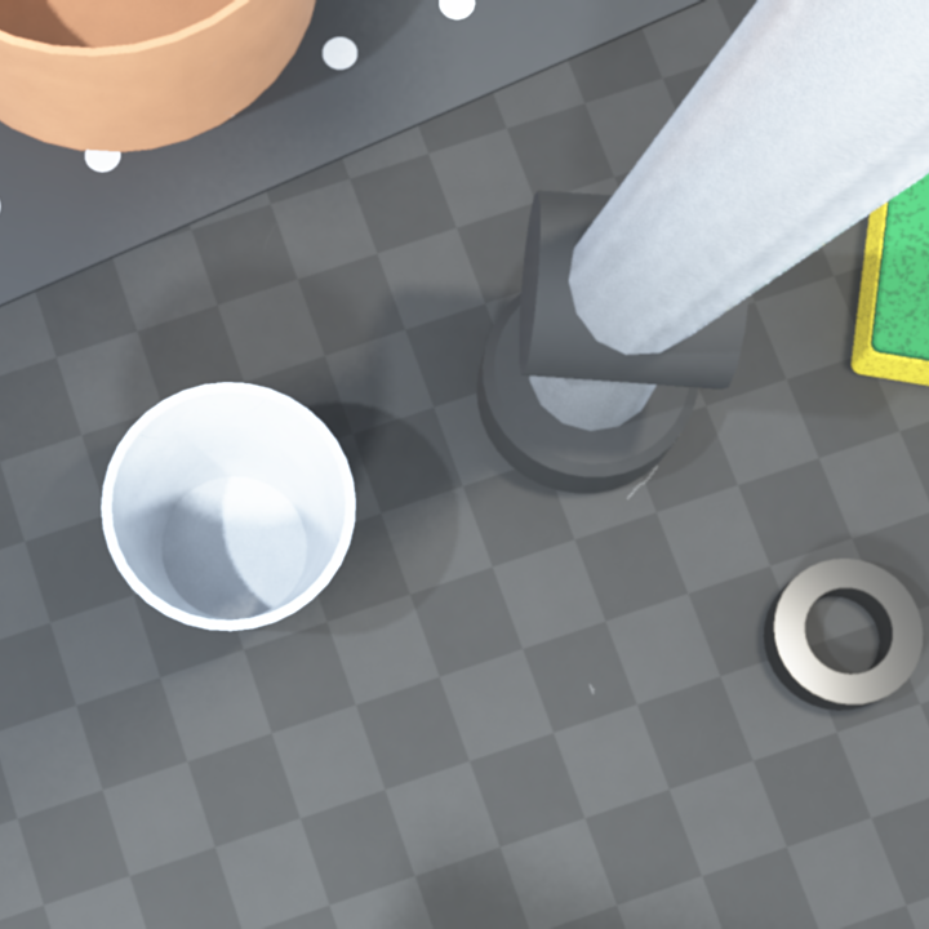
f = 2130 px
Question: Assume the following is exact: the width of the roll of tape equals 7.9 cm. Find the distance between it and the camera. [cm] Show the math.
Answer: Actual span ≈ 7.9 cm (from the question)
Edges: (772, 669), (913, 599)
Apparent span = sqrt((913 - 772)^2 + (669 - 599)^2) = 157 px
Depth = focal length * actual span / apparent span = 2130 * 7.9 / 157 = 107.2 cm
